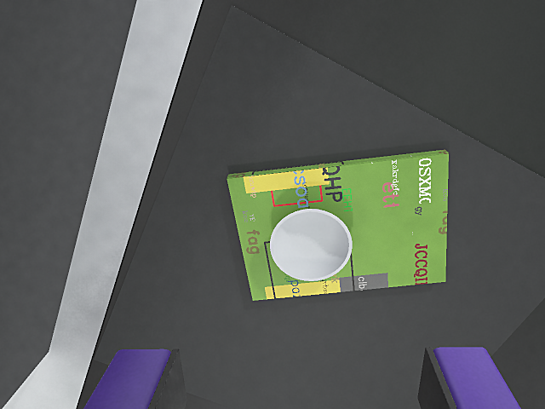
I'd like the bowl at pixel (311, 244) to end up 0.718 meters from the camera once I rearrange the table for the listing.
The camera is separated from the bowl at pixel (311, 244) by 0.389 meters.
